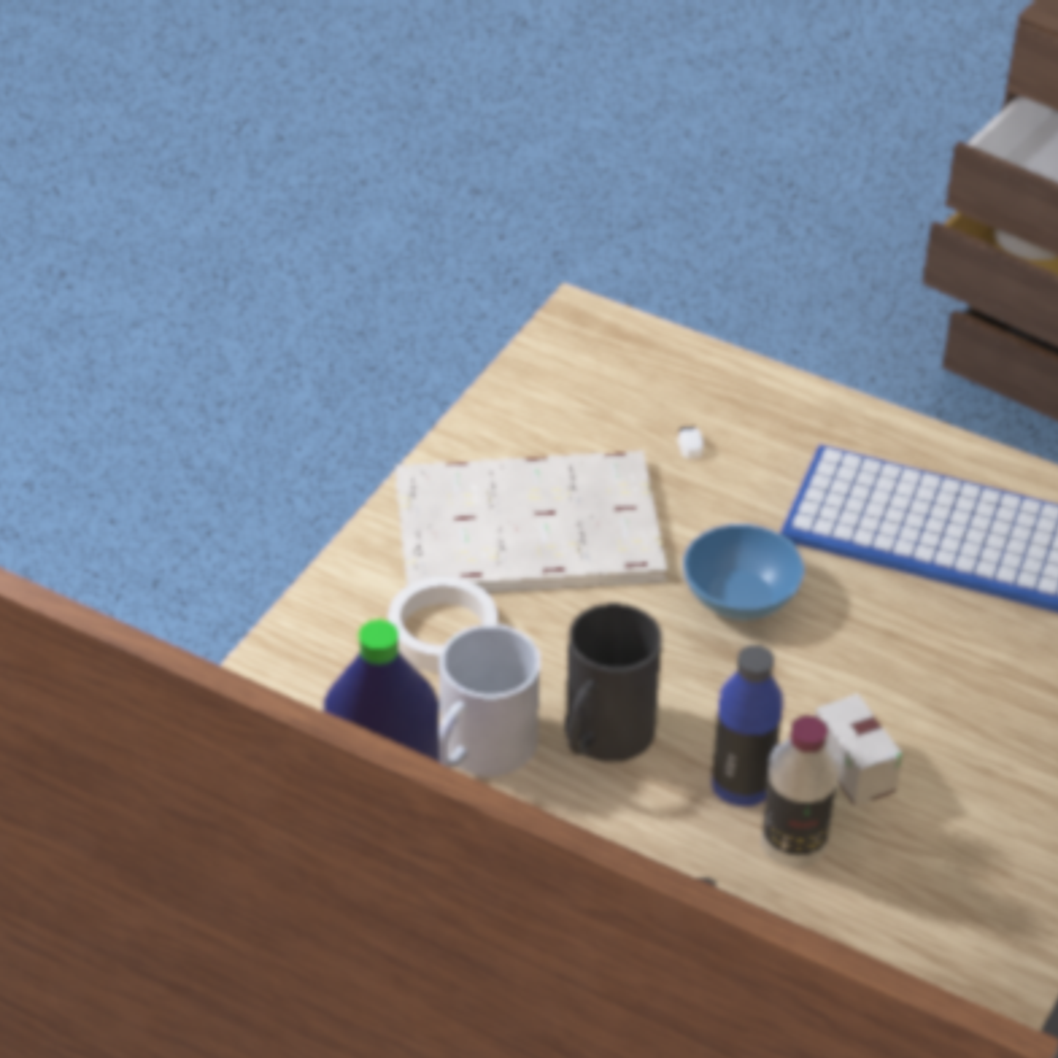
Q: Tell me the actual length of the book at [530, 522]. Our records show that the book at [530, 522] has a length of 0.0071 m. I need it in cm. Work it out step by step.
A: 0.0071 m can't be right, so I'll go by the picture.
Depth: about 247.7 cm
Edge pixels: (403, 531), (653, 516)
Size in the image = sqrt((653 - 403)^2 + (531 - 516)^2) = 250 px
Focal length: about 2710 px
Real size = depth * size in the image / focal length = 247.7 * 250 / 2710 = 22.9 cm
